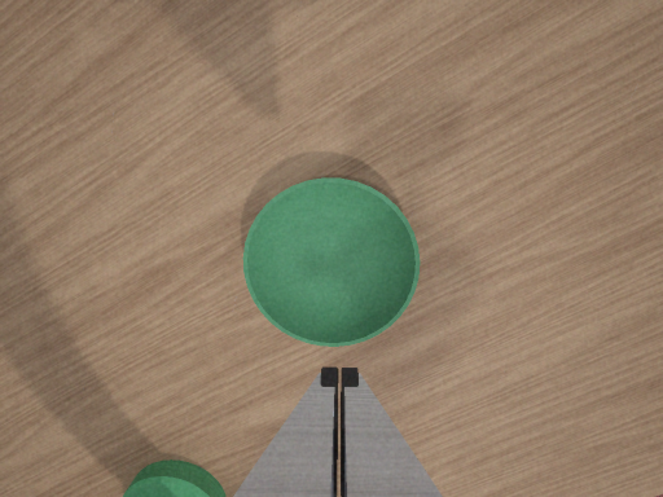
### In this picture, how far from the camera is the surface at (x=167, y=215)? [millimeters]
266

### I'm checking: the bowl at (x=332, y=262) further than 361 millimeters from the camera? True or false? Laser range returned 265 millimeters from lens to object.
False

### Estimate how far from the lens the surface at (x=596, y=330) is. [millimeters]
273

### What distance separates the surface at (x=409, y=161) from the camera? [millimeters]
248

